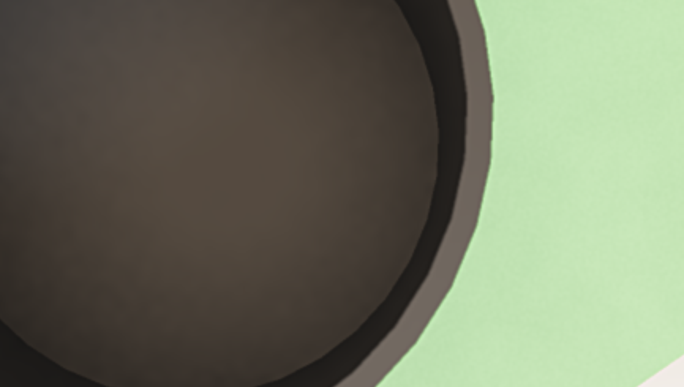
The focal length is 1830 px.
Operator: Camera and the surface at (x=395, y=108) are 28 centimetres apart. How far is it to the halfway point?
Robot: It works out to 14 centimetres.
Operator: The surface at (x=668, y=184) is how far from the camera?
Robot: That's 28.3 centimetres.
